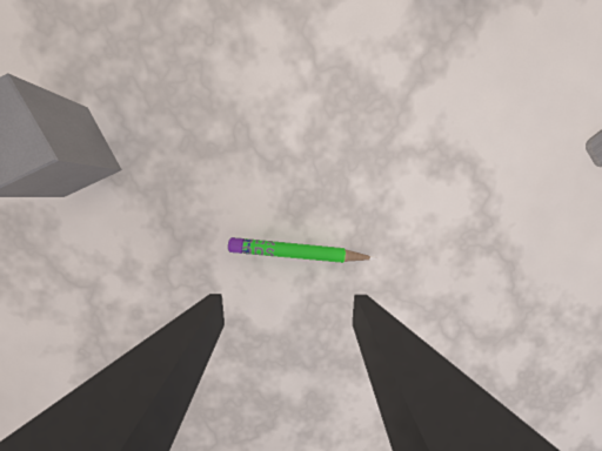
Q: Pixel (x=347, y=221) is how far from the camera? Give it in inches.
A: 5.9
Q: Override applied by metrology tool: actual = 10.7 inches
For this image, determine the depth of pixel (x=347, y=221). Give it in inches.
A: 10.7
